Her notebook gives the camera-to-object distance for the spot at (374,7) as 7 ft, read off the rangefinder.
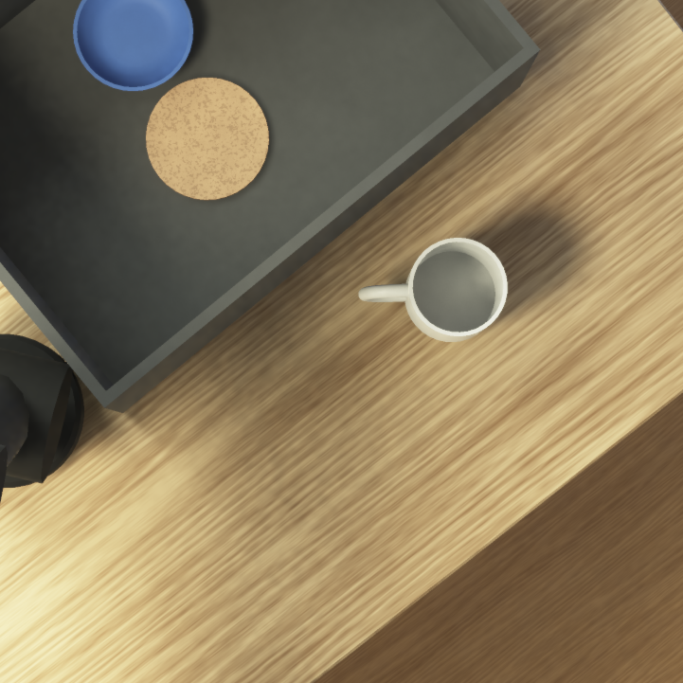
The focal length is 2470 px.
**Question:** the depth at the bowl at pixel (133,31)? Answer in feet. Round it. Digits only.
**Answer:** 7

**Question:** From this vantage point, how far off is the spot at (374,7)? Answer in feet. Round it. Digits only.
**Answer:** 7

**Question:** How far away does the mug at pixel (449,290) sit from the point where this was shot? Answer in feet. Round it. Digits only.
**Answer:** 7

